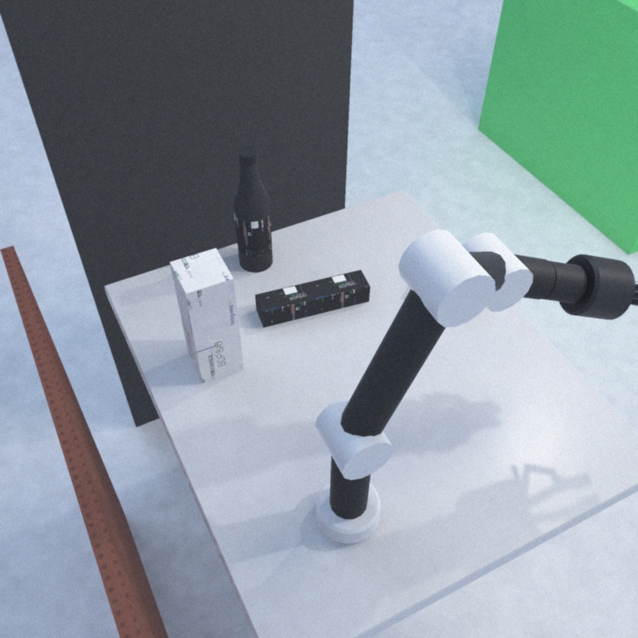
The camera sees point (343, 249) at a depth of 128.5 centimetres.
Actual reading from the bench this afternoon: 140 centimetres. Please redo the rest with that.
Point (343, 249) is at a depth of 140 centimetres.
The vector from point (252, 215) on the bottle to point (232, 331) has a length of 24.5 centimetres.
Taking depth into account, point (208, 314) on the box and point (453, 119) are 249 centimetres apart.
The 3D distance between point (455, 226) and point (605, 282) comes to 185.7 centimetres.
